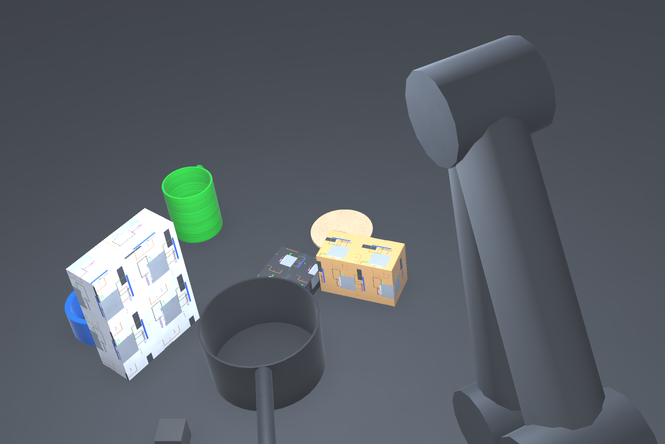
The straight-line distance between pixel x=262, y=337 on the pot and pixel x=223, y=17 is 0.98 meters.
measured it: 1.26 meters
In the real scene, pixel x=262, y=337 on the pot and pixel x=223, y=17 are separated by 1.26 meters, point to point.
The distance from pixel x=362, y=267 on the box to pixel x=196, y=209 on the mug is 0.4 meters.
